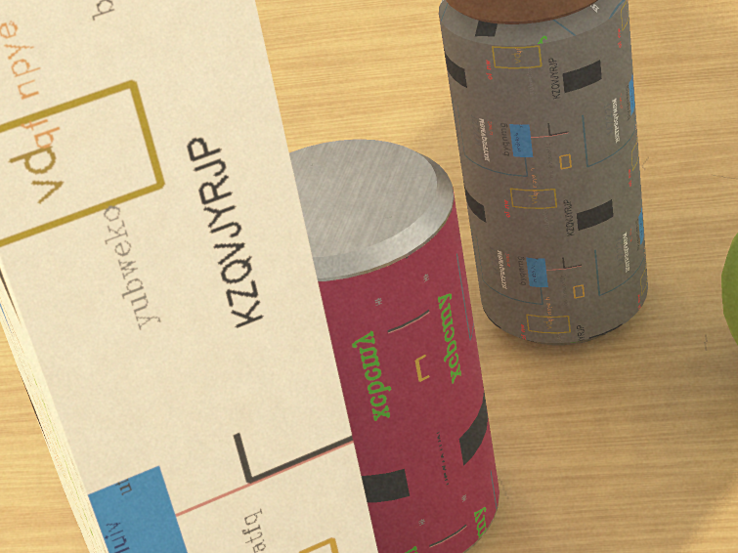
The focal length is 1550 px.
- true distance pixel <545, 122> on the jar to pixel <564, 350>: 0.1 m.
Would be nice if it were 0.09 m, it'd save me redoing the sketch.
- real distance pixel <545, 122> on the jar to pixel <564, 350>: 0.1 m.
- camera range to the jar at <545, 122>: 0.49 m.
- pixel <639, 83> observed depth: 0.69 m.
